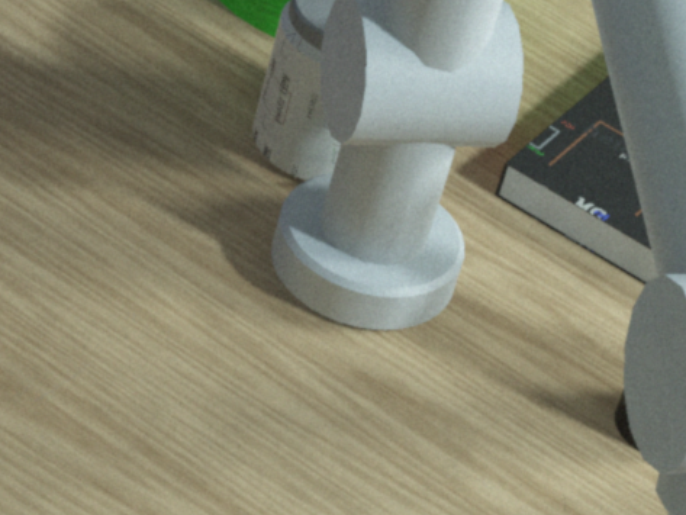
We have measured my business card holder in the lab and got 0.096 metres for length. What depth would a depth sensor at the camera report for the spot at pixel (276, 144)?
About 2.04 metres
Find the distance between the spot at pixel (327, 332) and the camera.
About 1.95 metres
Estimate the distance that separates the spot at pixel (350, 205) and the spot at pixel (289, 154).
About 0.12 metres
